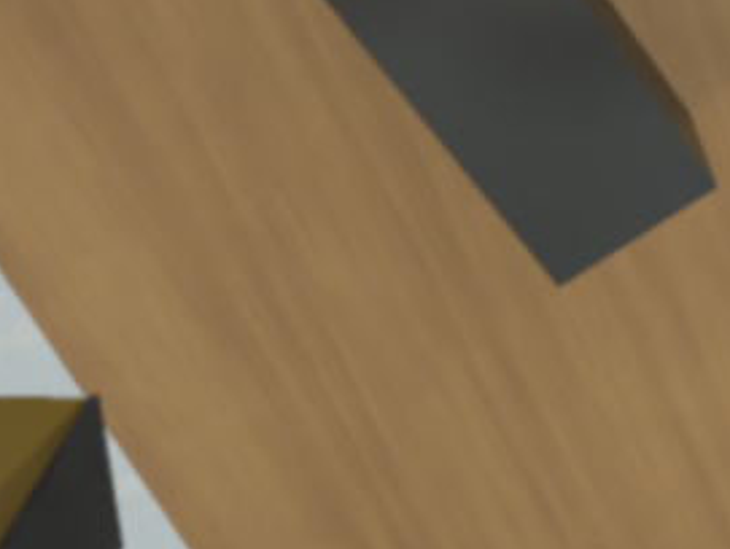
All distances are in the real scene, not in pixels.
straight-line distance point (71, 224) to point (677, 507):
5.9 in
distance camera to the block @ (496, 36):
6.7 in
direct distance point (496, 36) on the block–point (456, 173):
2.2 in
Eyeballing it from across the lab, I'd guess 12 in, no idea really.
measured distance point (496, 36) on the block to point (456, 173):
2.2 in
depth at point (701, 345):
9.1 in
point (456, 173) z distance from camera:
8.7 in
